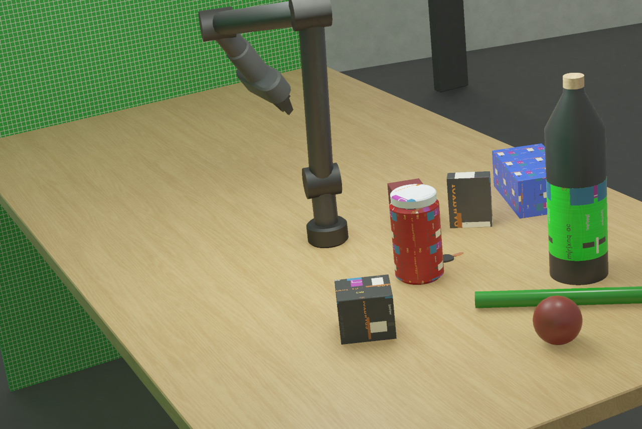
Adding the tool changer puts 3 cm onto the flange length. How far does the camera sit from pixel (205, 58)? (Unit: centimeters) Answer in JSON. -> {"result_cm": 305}
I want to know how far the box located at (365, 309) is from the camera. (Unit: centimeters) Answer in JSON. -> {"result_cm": 175}
